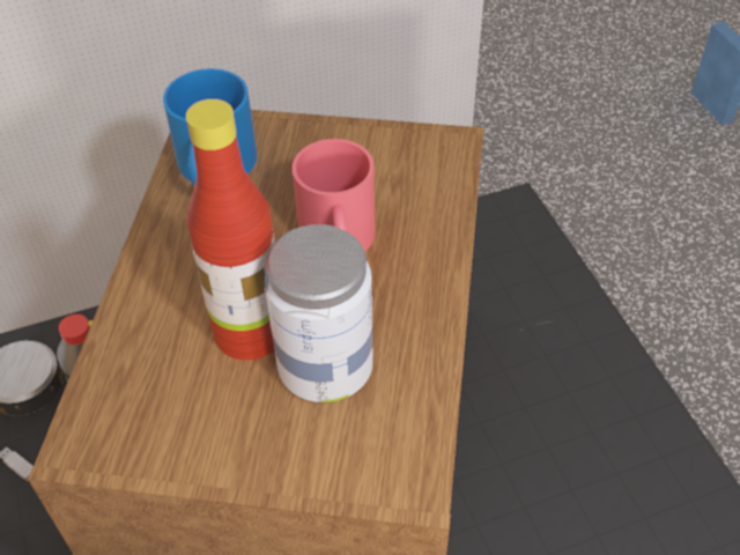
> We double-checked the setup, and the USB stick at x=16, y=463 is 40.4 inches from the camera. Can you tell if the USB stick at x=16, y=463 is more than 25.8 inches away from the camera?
Yes
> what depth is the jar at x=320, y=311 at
25.7 inches
